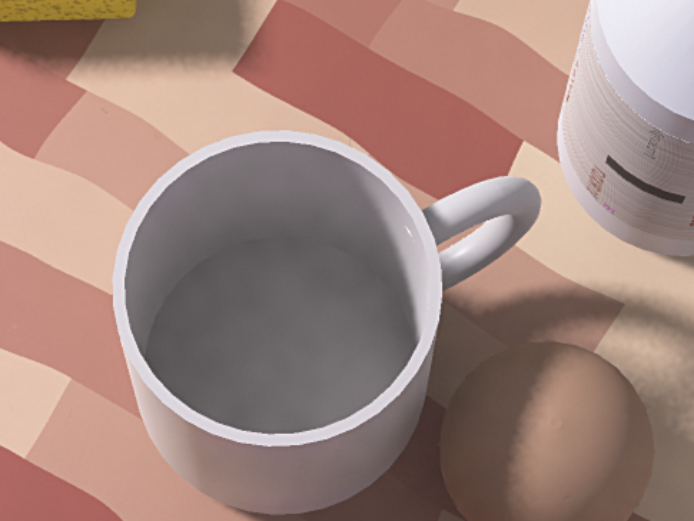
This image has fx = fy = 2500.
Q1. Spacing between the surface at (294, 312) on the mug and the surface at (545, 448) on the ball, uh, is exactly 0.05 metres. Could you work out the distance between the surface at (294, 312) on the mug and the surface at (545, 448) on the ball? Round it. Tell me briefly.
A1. I get 0.05 metres.

